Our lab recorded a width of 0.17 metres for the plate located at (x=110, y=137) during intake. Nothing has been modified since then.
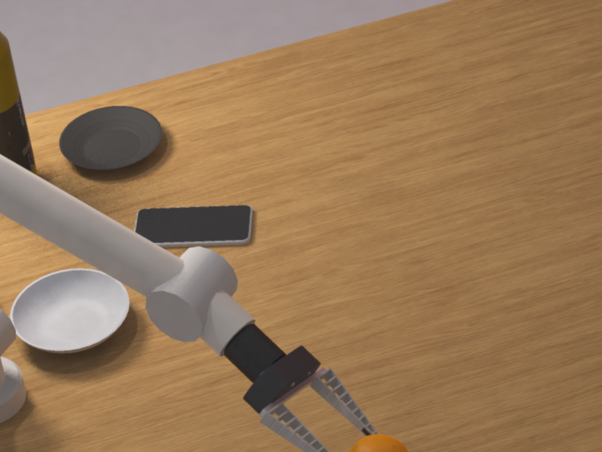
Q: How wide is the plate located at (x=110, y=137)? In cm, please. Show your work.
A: Physical size ≈ 17.0 cm (given)
No estimate is needed, so the answer is 17.0 cm.
